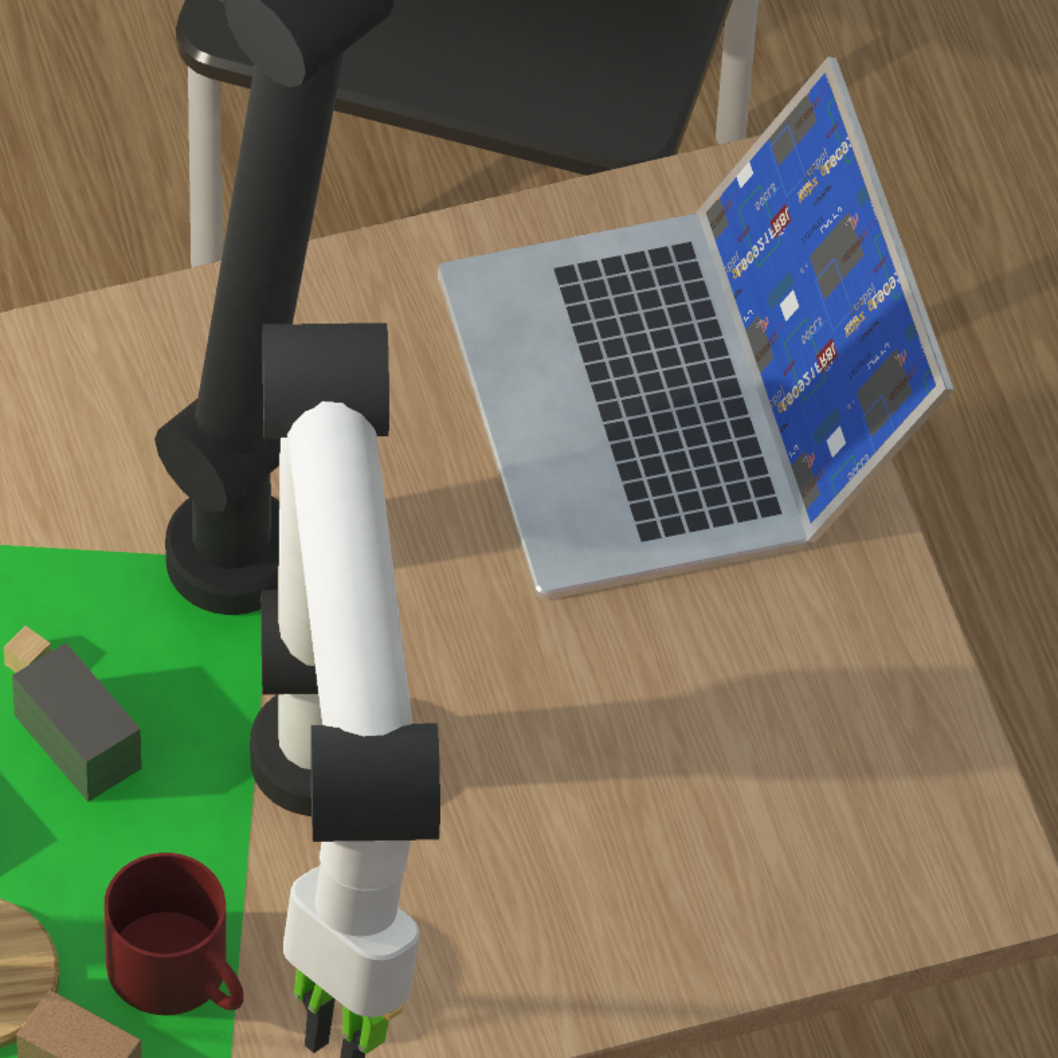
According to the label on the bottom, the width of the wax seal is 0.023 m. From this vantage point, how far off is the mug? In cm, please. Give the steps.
Real span ~ 8.6 cm
Edges: (105, 938), (224, 929)
Span in the image = sqrt((224 - 105)**2 + (938 - 929)**2) = 119 px
Focal length ~ 7230 px
Depth = focal length * real span / span in the image = 7230 * 8.6 / 119 = 522.5 cm
